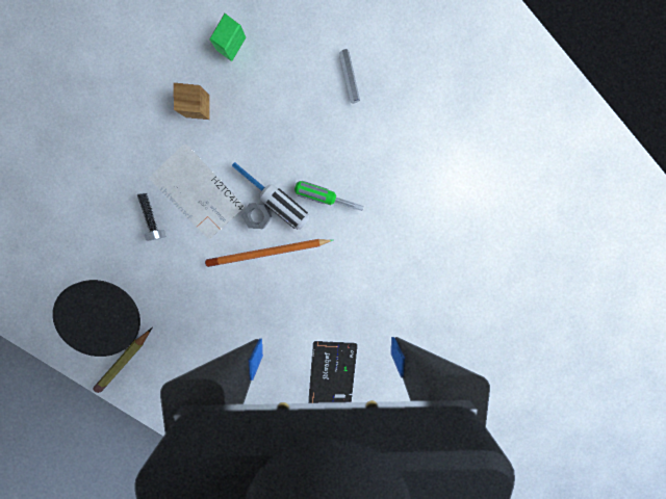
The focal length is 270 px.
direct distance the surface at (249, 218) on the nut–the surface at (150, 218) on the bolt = 0.099 m.
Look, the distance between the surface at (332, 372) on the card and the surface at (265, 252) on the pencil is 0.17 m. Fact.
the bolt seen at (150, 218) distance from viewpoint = 0.28 m.
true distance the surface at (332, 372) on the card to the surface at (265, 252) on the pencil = 0.17 m.
